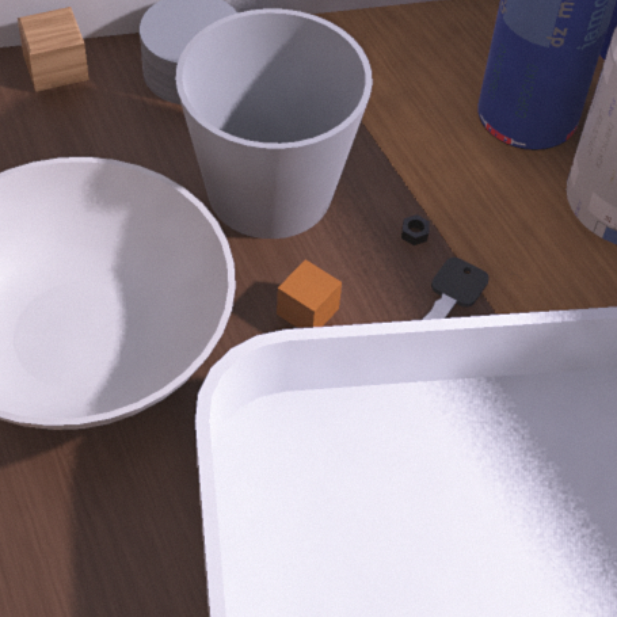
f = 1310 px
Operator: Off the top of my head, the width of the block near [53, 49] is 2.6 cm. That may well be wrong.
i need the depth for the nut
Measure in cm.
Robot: 64.9 centimetres
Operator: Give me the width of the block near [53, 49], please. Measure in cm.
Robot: 3.2 centimetres
